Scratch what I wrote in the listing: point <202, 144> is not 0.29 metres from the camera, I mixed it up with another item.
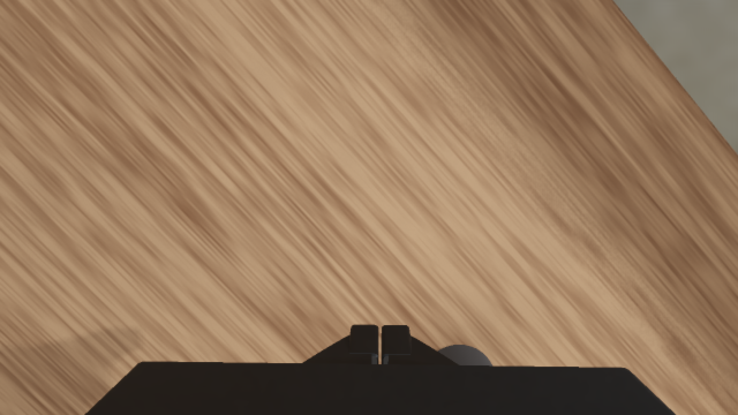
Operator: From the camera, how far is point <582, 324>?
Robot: Close to 0.262 metres.
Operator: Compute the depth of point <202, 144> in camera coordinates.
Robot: I'd estimate 0.25 metres.
